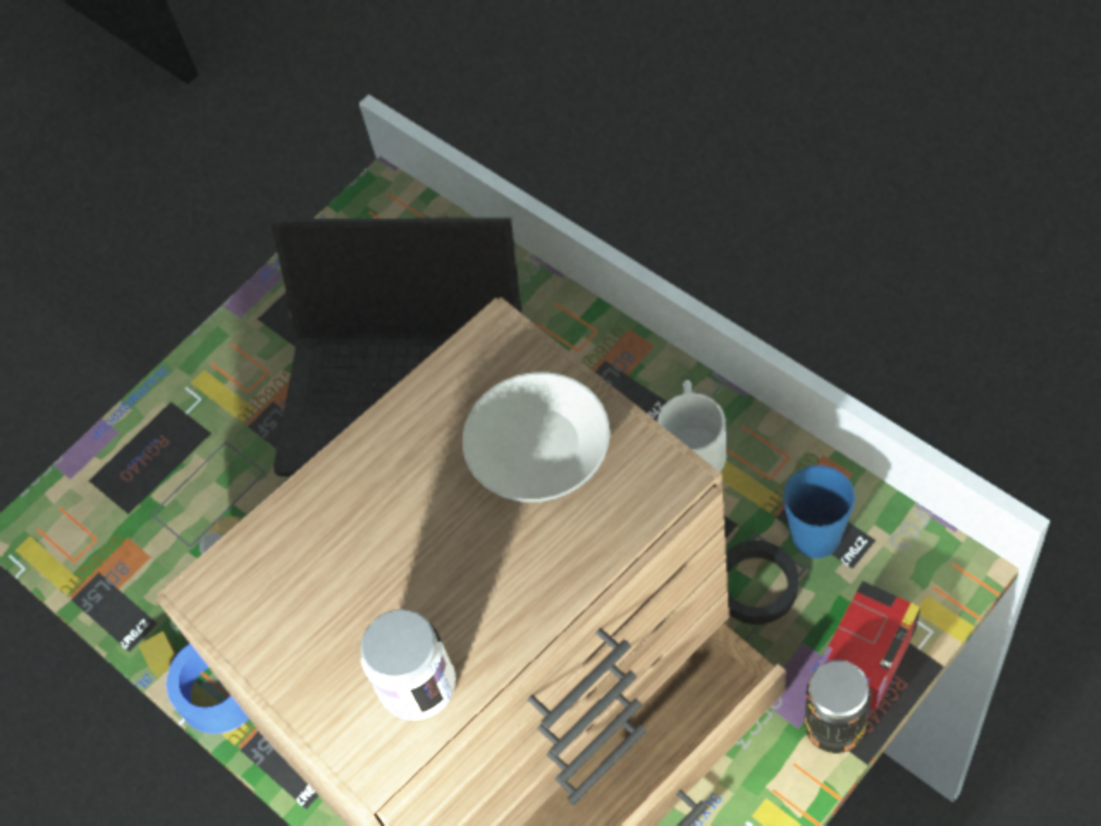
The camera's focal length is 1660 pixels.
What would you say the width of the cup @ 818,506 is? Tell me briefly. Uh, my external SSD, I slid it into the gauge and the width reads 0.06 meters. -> Probably around 0.08 meters.
